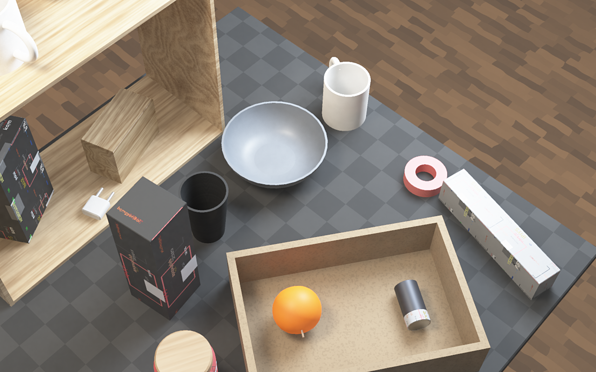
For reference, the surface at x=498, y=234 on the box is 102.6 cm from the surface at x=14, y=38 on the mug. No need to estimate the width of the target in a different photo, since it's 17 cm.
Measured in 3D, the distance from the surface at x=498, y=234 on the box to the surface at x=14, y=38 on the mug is 102.6 cm.
